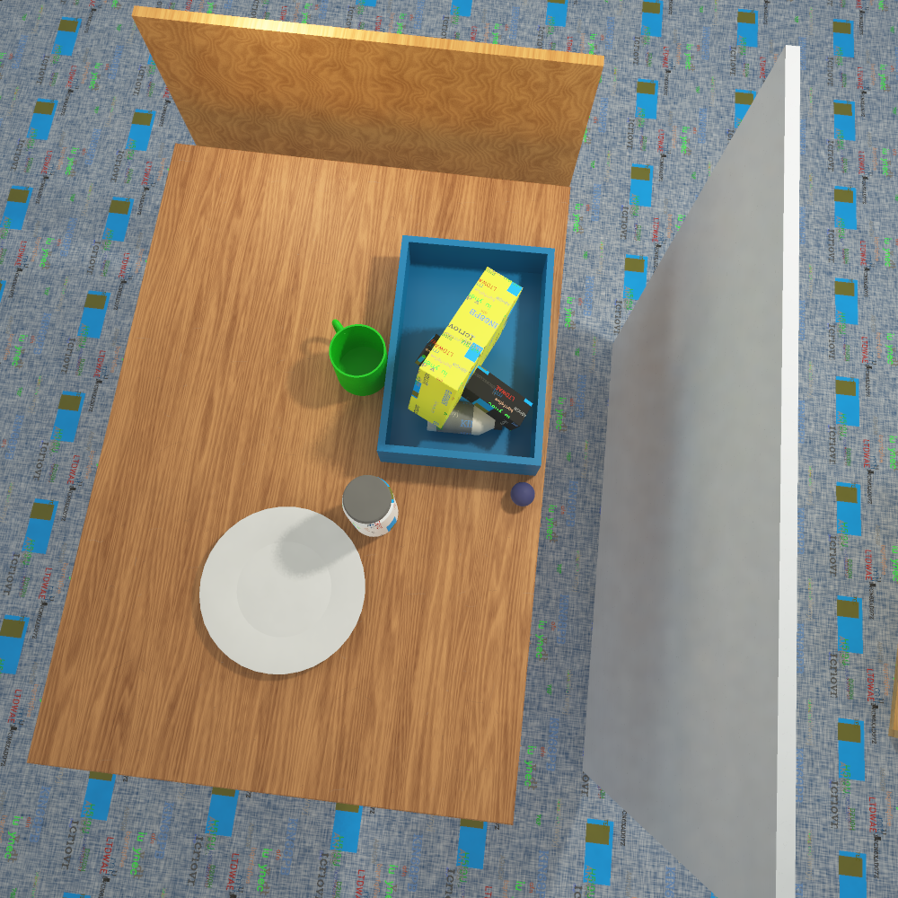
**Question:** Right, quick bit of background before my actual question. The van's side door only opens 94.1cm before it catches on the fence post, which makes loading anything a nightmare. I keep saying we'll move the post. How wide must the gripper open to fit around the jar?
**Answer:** 7.4cm

